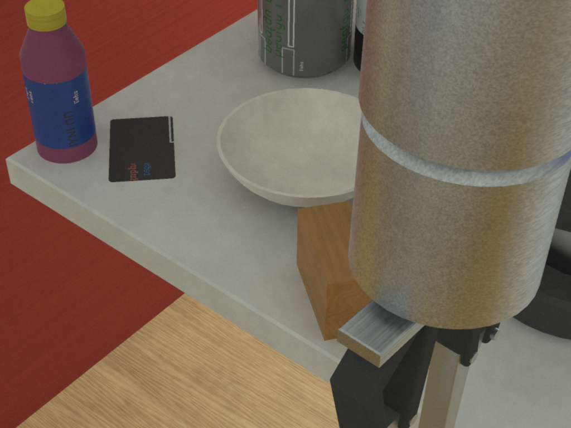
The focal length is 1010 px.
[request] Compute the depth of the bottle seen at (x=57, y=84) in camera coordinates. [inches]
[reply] 30.9 inches
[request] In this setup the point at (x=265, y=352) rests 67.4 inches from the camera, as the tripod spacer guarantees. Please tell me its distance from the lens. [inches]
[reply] 67.4 inches
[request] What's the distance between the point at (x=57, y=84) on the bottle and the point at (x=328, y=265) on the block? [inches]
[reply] 10.7 inches
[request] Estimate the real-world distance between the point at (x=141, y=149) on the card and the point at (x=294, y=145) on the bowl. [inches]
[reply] 5 inches
